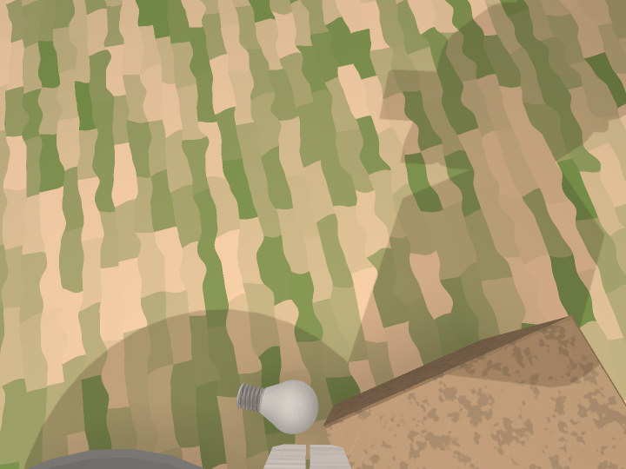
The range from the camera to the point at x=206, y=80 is 285 millimeters.
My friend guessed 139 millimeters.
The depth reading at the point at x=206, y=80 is 285 millimeters.
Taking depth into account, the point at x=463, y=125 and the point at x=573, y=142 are 62 millimeters apart.
